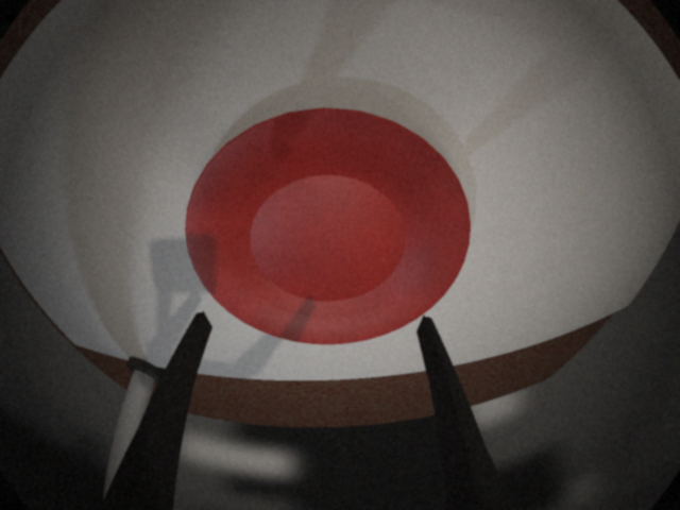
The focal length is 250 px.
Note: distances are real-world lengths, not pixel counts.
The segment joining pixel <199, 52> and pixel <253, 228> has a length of 13.2 cm.
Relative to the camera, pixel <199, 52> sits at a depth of 9.9 cm.
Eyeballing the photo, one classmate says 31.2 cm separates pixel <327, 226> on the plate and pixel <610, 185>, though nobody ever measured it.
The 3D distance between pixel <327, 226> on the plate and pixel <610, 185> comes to 32.3 cm.
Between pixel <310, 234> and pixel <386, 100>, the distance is 10.7 cm.
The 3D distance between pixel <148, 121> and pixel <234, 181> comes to 8.5 cm.
